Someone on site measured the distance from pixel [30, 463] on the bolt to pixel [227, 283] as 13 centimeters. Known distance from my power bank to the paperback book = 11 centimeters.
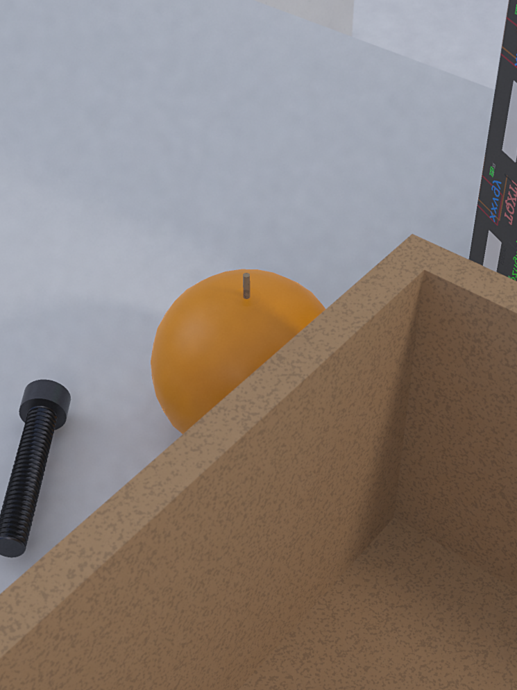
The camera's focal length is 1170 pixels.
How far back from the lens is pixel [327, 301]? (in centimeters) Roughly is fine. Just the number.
69

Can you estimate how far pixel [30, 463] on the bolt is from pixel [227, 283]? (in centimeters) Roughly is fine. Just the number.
13

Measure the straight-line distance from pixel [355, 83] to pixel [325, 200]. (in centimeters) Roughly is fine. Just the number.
15

